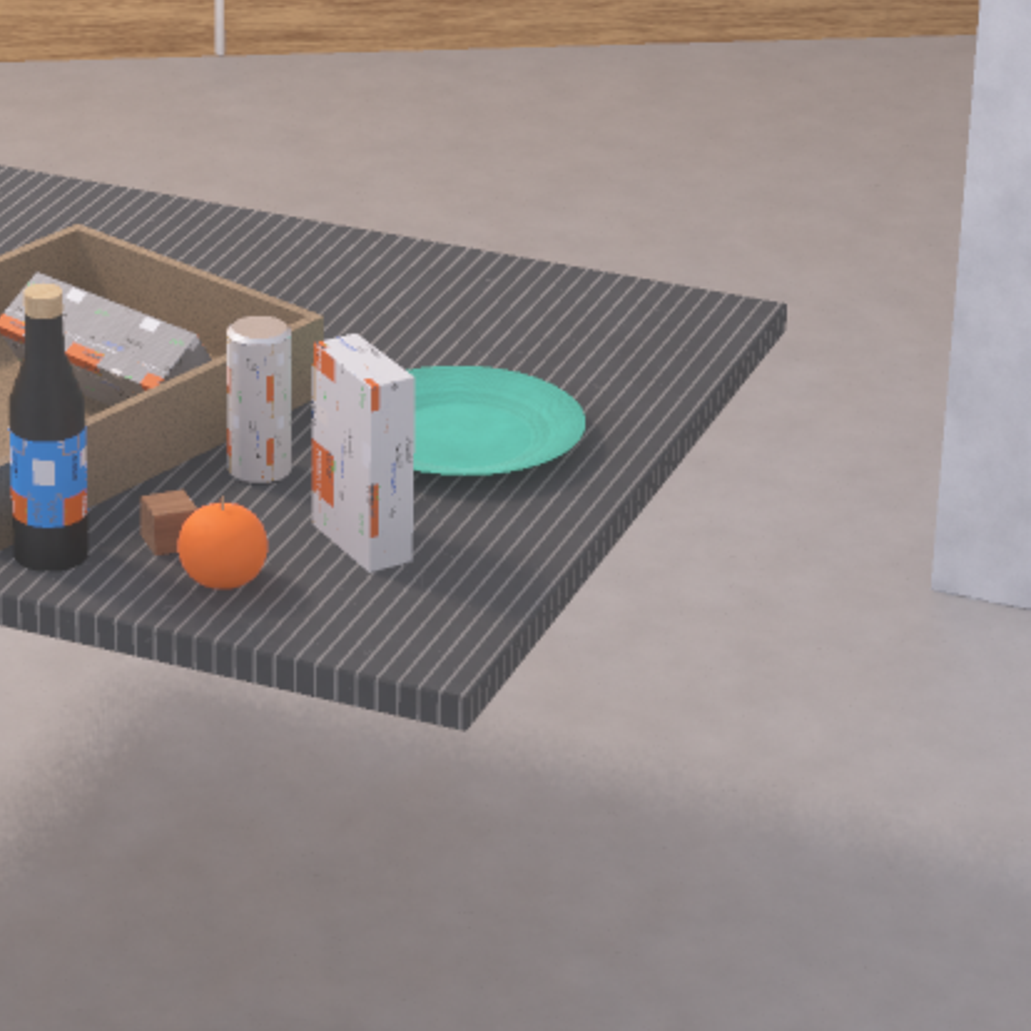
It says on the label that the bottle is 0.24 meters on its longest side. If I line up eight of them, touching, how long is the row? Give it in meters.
That would be 1.92 meters.
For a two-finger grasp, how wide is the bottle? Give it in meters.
The bottle measures 0.06 meters across.
